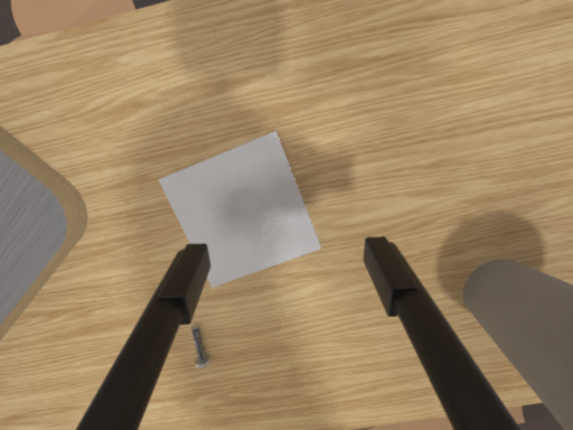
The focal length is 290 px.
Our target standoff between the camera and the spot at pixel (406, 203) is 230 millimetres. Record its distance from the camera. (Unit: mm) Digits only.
202
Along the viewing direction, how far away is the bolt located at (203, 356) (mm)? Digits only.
229
